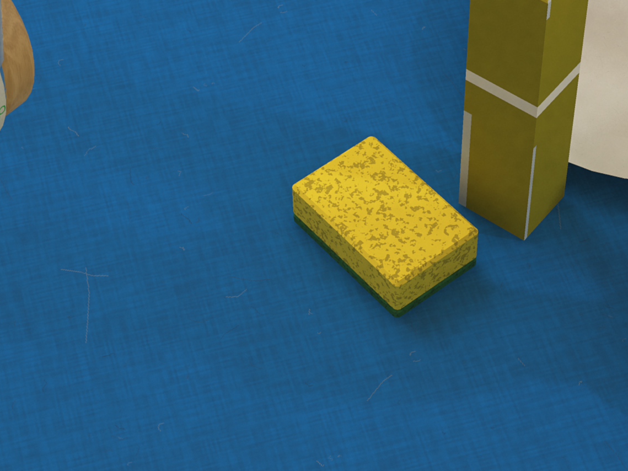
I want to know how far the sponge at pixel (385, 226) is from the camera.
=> around 102.1 cm
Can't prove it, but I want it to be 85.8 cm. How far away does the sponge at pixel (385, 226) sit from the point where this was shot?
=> around 102.1 cm
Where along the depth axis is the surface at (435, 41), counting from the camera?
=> around 114.4 cm
